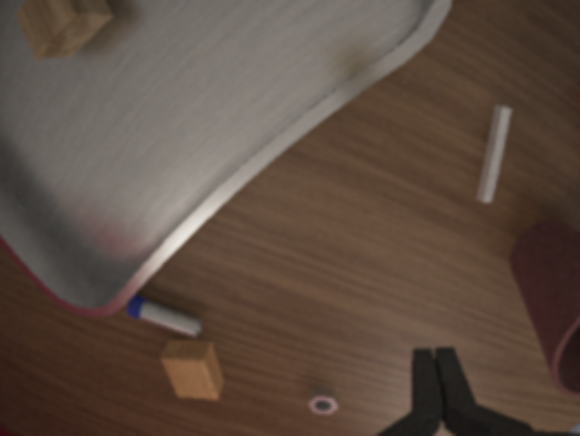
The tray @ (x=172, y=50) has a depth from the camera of 17.3 centimetres.
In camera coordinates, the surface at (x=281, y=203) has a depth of 19.9 centimetres.
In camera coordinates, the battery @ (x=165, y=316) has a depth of 22.6 centimetres.
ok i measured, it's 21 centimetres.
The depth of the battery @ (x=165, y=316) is 21 centimetres.
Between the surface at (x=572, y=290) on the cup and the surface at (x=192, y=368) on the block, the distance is 20.8 centimetres.
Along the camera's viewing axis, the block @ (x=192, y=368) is 21.4 centimetres out.
